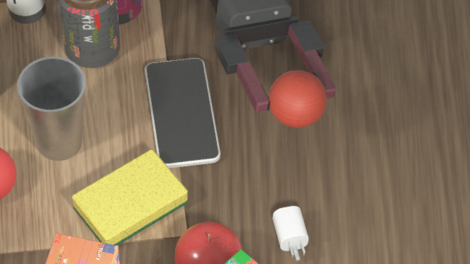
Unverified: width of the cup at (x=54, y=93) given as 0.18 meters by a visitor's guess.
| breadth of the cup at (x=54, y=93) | 0.06 meters. |
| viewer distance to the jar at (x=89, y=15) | 1.76 meters. |
